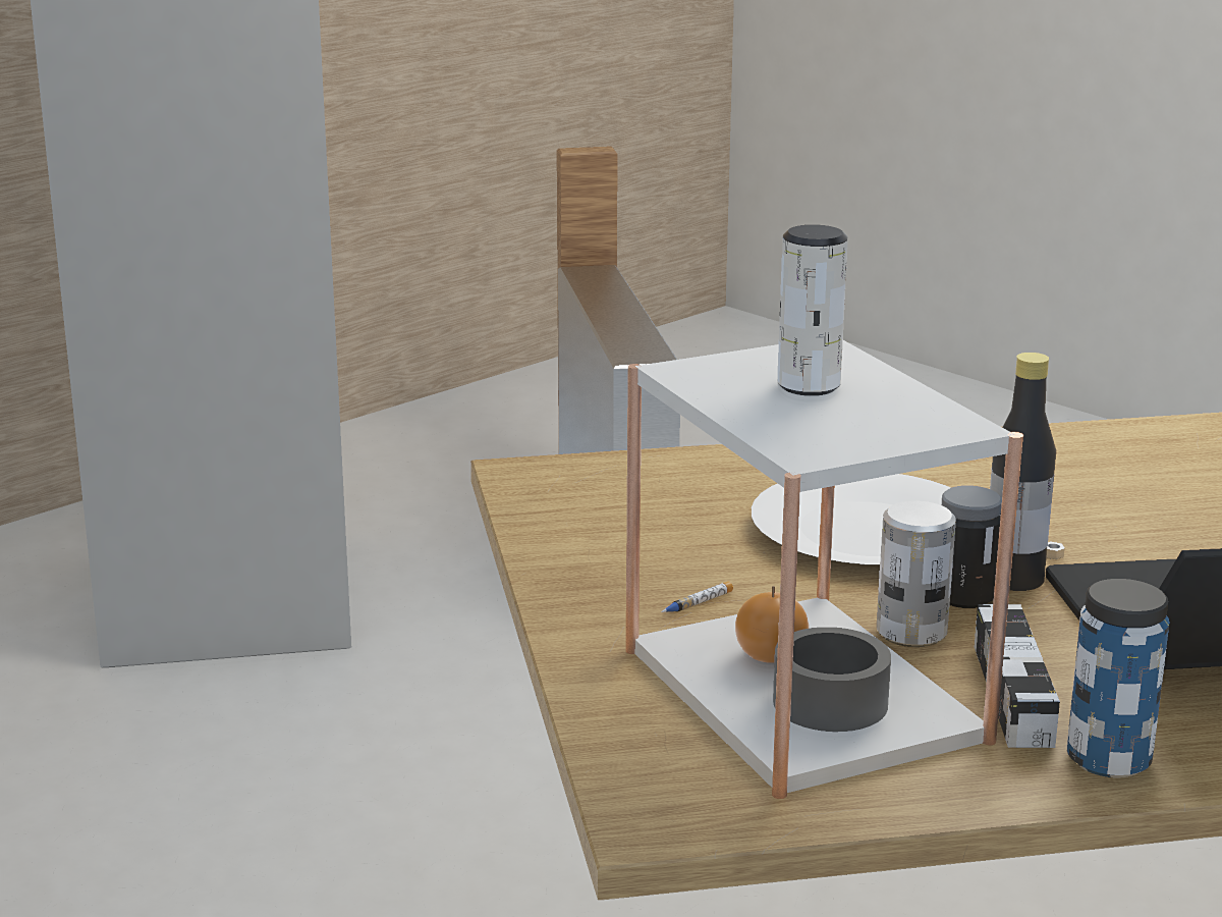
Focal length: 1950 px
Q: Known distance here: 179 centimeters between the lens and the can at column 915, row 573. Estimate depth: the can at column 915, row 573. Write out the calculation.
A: Distance ≈ 179.0 cm (your figure)
No estimate is needed, so the answer is 179.0 cm.
